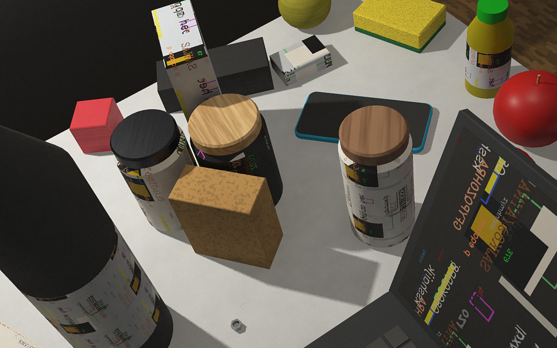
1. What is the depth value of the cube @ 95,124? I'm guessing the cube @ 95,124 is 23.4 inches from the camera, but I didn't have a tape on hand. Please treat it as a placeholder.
31 inches.
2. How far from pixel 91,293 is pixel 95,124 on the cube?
12.2 inches.
